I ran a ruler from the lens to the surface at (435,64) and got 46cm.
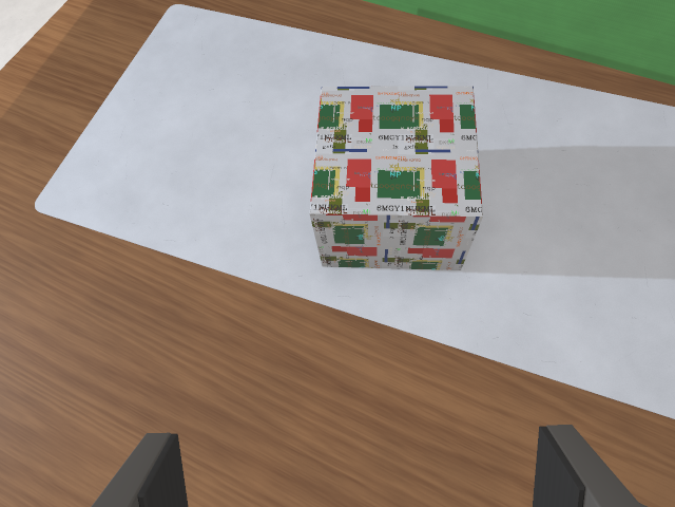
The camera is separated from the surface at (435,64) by 46cm.
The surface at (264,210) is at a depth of 40.6cm.
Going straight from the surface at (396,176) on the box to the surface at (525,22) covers 56.6cm.
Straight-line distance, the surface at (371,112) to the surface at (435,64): 16.4cm.
